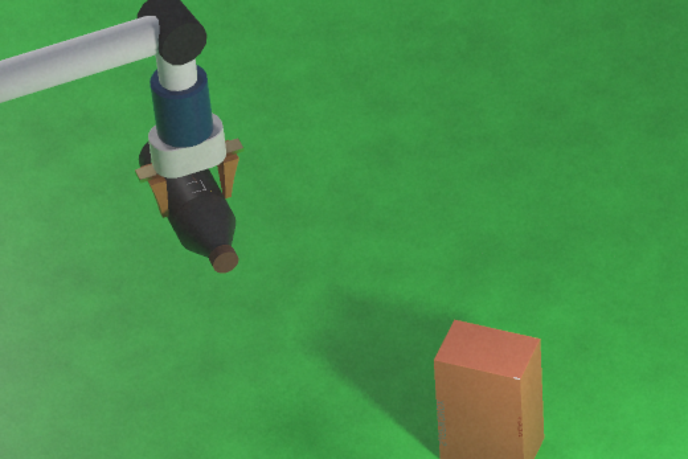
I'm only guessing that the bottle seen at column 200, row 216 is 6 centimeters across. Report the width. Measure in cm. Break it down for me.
Distance from the camera: about 486.5 cm
Edges: (177, 234), (229, 207)
Apparent span = sqrt((229 - 177)^2 + (234 - 207)^2) = 59 px
Focal length: about 4390 px
True span = distance from the camera * apparent span / focal length = 486.5 * 59 / 4390 = 6.5 cm
